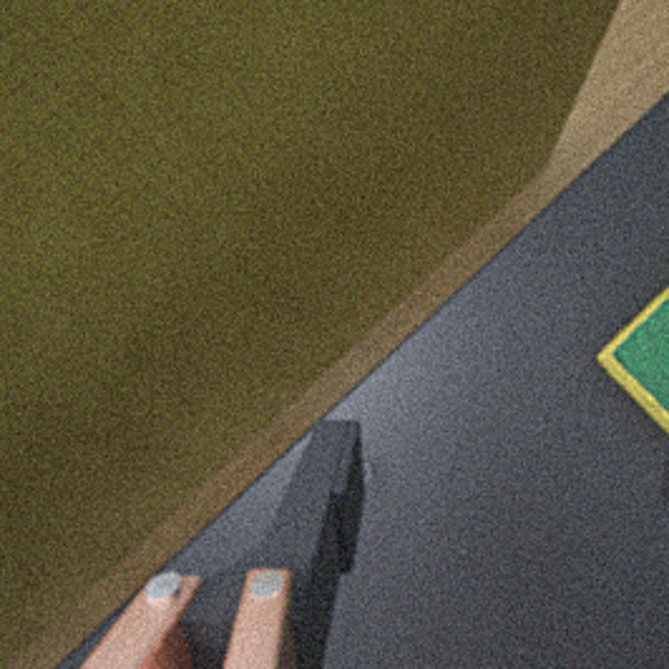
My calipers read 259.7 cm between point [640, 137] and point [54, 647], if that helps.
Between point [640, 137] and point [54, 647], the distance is 259.7 cm.
